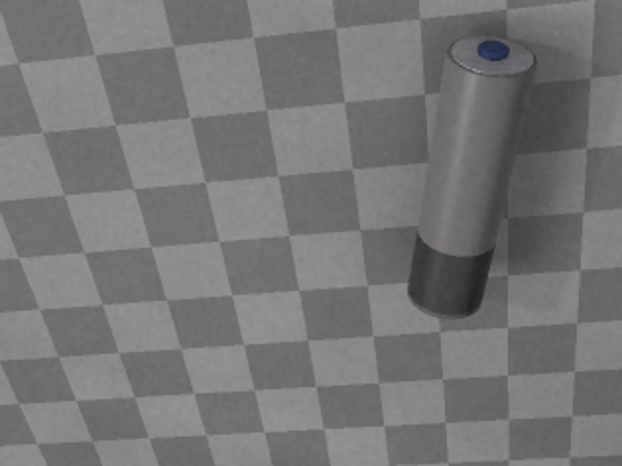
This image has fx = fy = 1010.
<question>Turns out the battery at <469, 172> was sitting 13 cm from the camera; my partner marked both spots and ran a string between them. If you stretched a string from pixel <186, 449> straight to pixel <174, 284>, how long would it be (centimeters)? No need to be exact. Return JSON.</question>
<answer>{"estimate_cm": 4}</answer>
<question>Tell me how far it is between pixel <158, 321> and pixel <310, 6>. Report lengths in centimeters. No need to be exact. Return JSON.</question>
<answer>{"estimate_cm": 6}</answer>
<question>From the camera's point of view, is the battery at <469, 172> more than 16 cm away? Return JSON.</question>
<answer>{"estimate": false}</answer>
